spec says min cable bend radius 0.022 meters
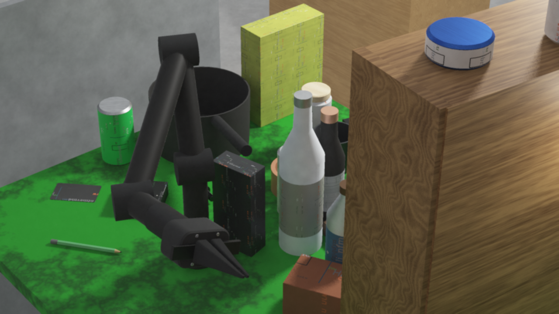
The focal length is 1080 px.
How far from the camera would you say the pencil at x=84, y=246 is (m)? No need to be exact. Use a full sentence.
The z-distance from the camera to the pencil at x=84, y=246 is 1.9 meters.
